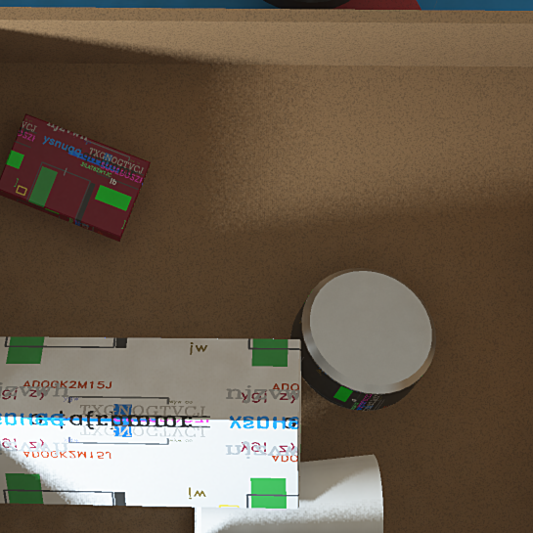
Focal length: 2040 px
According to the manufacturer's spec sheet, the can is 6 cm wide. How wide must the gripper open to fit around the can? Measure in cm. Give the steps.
Actual size ≈ 6.0 cm (given)
Answer: 6.0 cm
